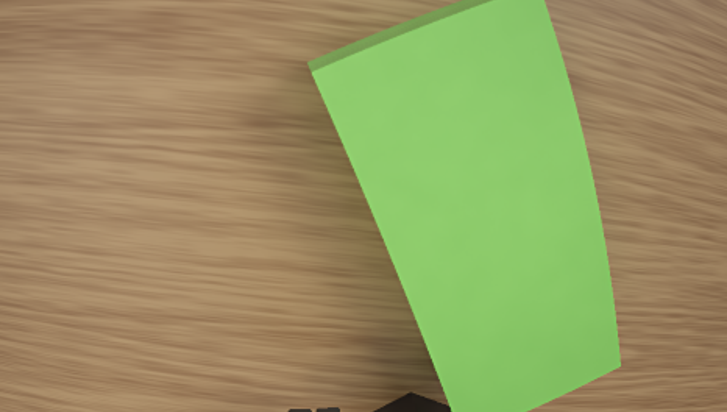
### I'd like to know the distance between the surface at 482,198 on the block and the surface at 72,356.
approximately 4.1 inches

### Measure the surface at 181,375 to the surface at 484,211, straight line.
approximately 3.3 inches

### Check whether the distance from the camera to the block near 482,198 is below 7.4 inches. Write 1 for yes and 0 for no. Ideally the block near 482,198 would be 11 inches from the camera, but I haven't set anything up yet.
1

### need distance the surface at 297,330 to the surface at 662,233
approximately 3.8 inches

